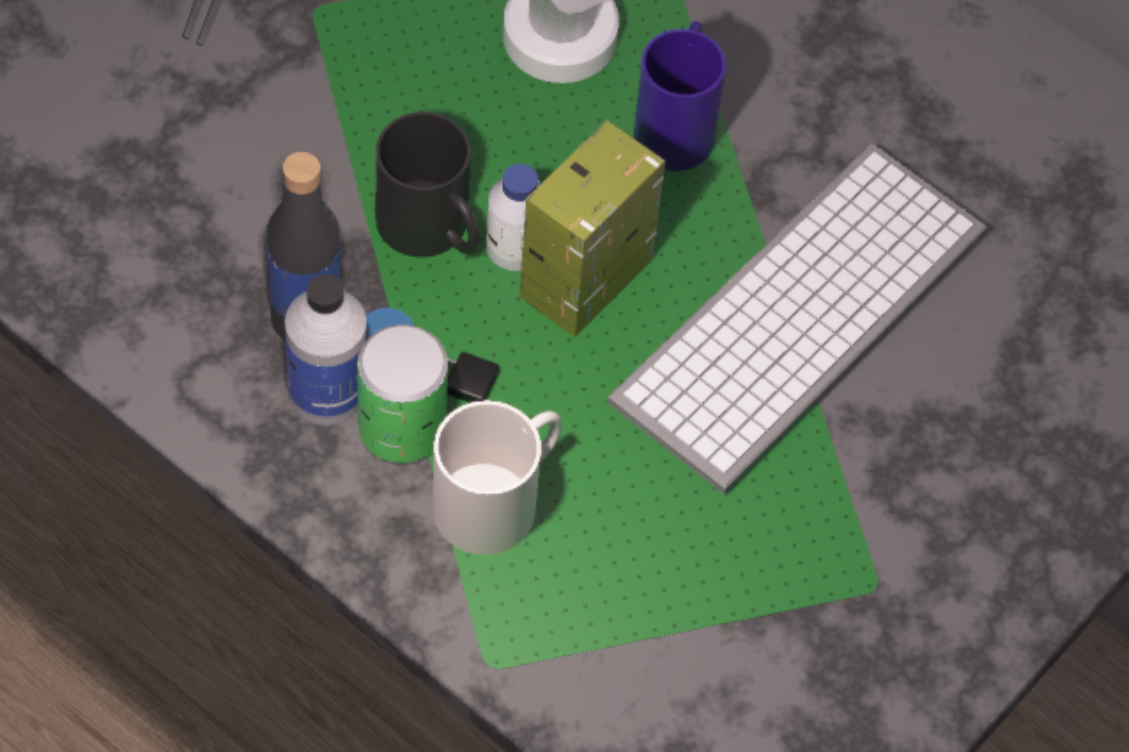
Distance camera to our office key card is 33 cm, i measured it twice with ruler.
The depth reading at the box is 292 cm.
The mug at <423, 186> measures 8 cm across.
